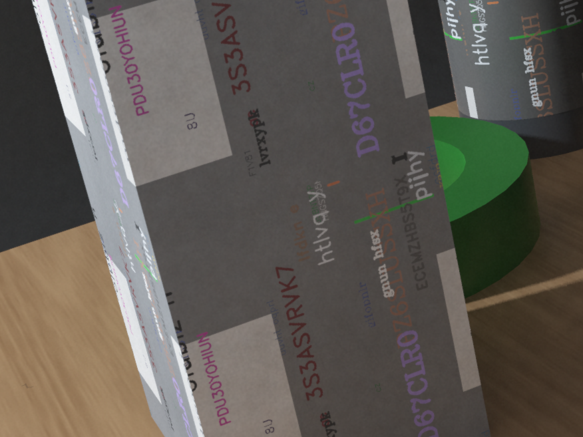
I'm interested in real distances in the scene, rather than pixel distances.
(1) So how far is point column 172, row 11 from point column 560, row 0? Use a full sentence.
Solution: The direct distance between point column 172, row 11 and point column 560, row 0 works out to 231 mm.
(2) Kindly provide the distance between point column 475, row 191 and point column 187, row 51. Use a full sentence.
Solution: As the crow flies, point column 475, row 191 to point column 187, row 51 is 154 mm.
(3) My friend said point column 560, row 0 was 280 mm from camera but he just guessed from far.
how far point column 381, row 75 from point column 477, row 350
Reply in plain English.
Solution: Straight-line distance, point column 381, row 75 to point column 477, row 350: 105 mm.
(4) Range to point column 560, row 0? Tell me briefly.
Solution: Point column 560, row 0 sits 479 mm from the camera.
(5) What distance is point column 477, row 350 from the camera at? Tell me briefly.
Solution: The scene depth at point column 477, row 350 is 377 mm.
